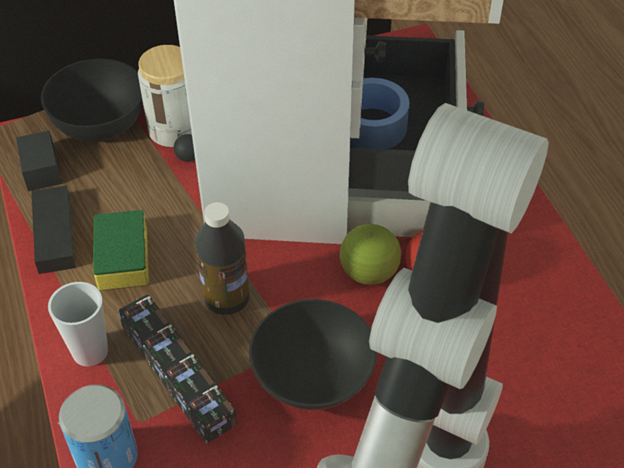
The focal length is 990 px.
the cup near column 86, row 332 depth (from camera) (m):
1.22
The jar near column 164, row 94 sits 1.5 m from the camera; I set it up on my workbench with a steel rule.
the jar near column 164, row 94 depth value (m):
1.5
